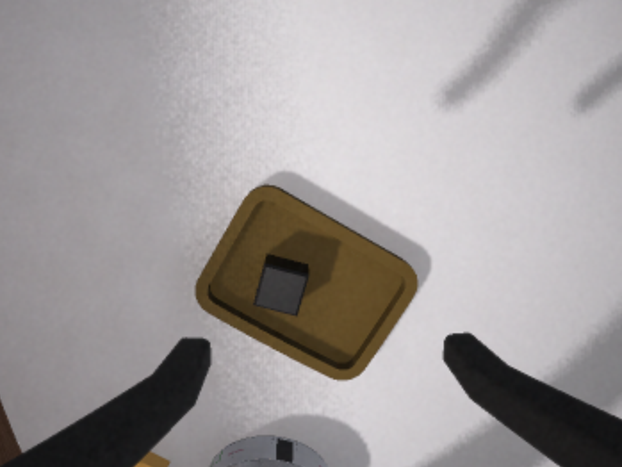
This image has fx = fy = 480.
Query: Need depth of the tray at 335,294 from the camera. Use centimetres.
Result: 28.3 centimetres
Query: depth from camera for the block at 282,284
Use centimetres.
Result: 25.5 centimetres
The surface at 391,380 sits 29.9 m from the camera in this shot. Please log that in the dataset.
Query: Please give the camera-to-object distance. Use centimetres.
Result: I think there's been a mix-up: it looks like 29.9 centimetres, not 29.9 m.
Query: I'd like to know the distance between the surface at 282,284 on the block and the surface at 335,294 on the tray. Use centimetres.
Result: 4.2 centimetres
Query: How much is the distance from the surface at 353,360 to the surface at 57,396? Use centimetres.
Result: 20.5 centimetres
